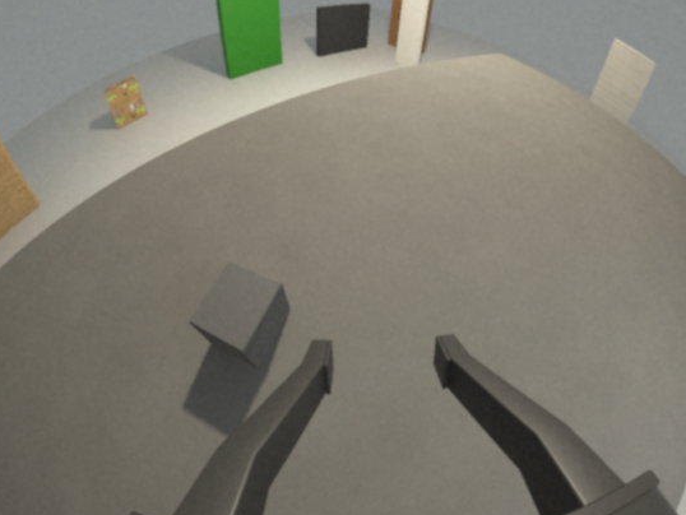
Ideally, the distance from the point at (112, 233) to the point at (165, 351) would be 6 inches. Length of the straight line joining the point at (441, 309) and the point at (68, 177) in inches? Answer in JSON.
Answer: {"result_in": 91}
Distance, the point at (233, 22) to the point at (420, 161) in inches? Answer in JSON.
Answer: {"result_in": 90}
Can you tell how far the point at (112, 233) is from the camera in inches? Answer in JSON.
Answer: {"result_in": 12}
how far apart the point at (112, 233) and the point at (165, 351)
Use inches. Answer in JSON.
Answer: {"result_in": 8}
